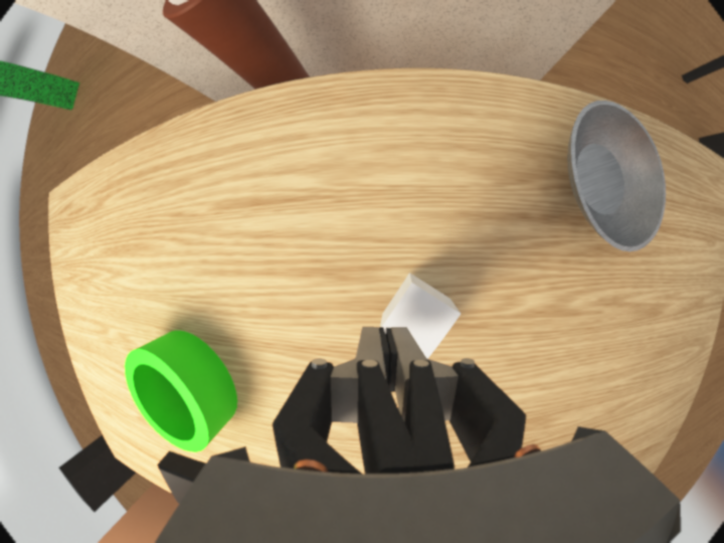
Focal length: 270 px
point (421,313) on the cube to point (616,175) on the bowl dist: 18.4 cm.
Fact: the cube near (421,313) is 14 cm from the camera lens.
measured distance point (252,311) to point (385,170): 13.5 cm.
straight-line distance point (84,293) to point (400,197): 40.4 cm.
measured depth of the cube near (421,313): 14 cm.
